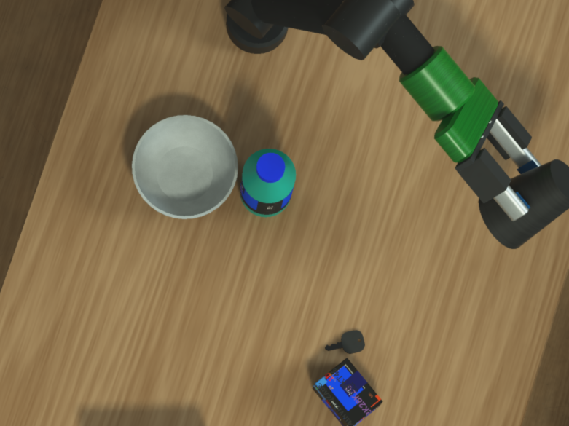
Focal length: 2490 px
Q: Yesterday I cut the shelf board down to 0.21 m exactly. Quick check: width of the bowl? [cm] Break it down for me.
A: Distance ≈ 274.0 cm
Opposite edges: (148, 203), (221, 130)
Span in the image = √((221 - 148)² + (203 - 130)²) = 103 px
Physical span = distance · span in the image / focal length = 274.0 · 103 / 2490 = 11.3 cm
